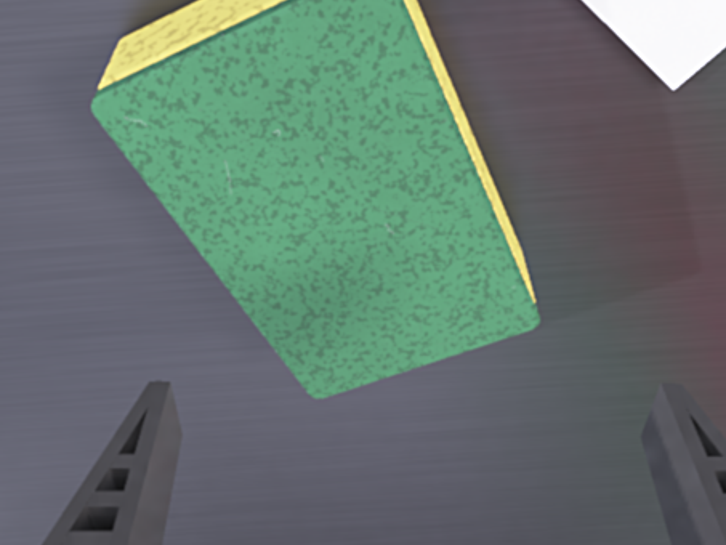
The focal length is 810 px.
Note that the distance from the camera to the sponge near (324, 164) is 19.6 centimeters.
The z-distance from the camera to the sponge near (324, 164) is 19.6 centimeters.
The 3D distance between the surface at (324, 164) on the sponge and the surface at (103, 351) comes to 13 centimeters.
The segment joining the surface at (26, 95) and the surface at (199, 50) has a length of 6.9 centimeters.
